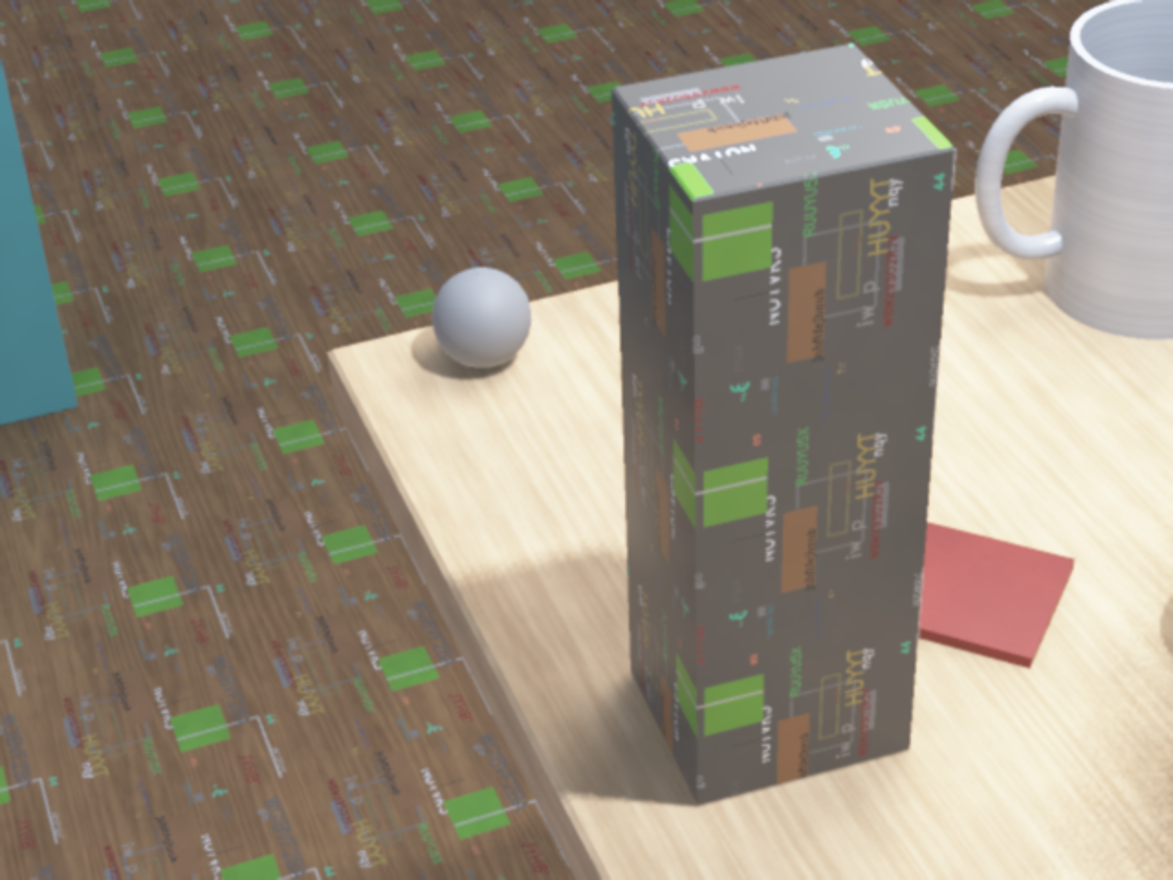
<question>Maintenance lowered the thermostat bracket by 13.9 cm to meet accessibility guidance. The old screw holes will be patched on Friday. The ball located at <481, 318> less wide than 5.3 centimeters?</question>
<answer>yes</answer>
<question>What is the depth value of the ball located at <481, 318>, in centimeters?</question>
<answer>around 82.5 centimeters</answer>
